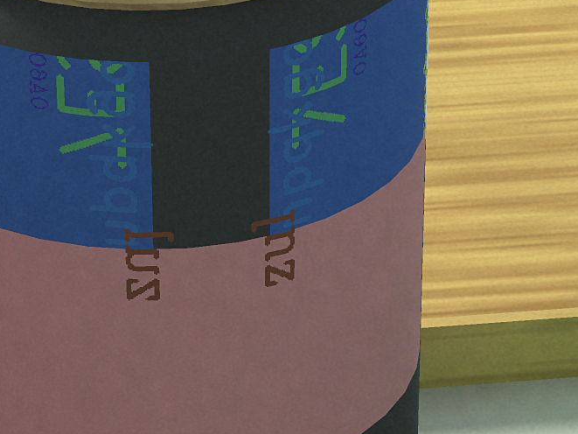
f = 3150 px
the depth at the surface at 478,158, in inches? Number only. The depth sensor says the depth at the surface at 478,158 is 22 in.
22

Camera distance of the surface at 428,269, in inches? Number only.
20.7

